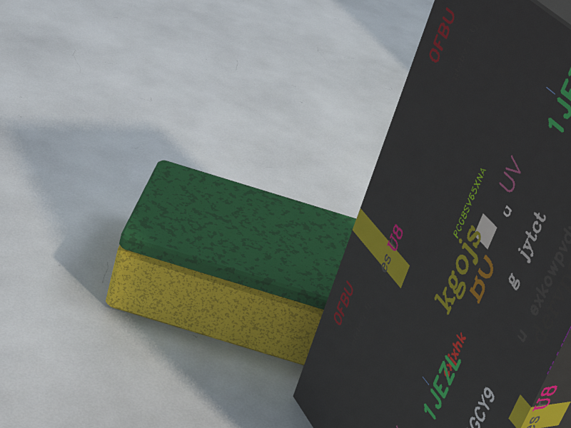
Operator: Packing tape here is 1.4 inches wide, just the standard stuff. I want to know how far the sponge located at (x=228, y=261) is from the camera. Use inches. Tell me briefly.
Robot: Close to 16.9 inches.
